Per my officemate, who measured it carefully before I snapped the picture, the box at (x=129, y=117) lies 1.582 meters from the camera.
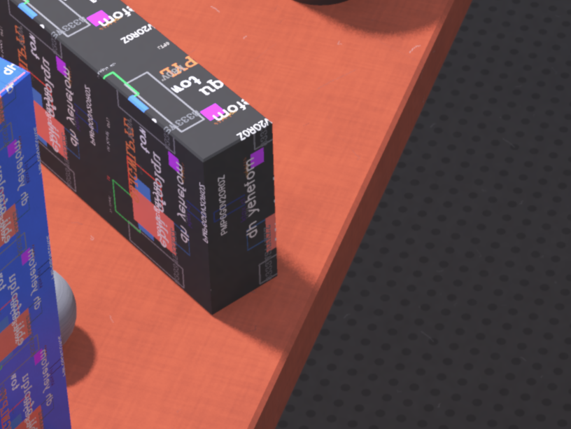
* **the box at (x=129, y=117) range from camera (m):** 1.582
